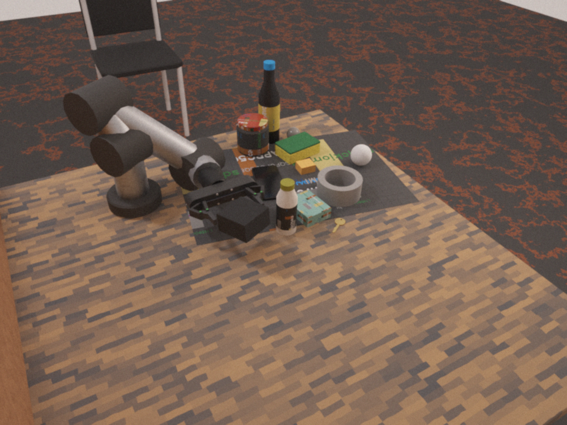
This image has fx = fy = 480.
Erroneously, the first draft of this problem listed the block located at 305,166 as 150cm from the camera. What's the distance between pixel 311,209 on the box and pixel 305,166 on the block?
around 19.2cm
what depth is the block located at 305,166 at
around 124.8cm
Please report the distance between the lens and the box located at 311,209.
around 109.3cm
